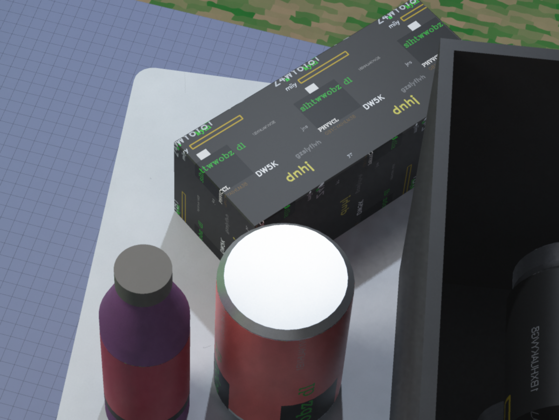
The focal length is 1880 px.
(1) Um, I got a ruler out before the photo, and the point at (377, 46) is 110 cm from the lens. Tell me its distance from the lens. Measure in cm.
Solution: 110 cm
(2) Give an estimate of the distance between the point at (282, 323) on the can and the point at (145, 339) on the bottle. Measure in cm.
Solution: 6.9 cm
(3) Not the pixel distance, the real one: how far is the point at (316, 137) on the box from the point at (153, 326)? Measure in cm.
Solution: 17.9 cm
